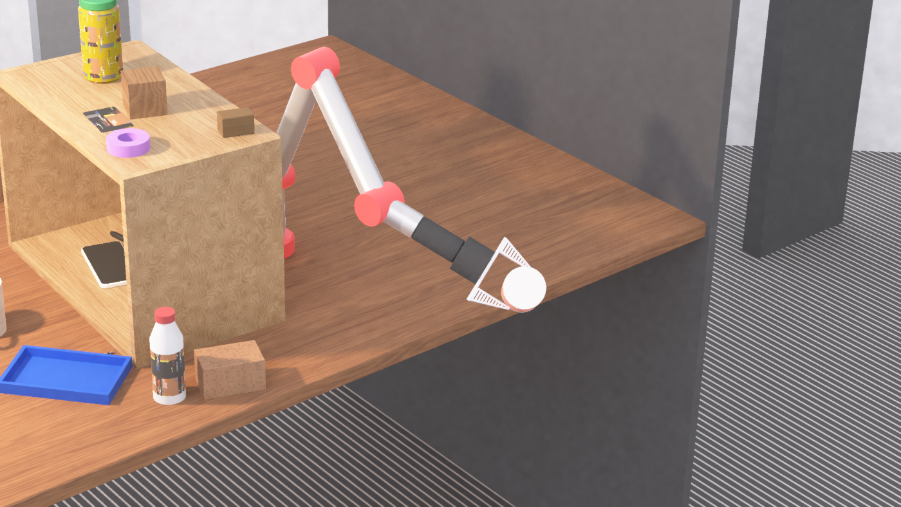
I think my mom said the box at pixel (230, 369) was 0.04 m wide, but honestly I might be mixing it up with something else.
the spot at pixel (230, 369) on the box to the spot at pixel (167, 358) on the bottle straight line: 0.1 m
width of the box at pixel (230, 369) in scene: 0.11 m
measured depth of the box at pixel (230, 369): 2.83 m
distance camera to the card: 2.94 m
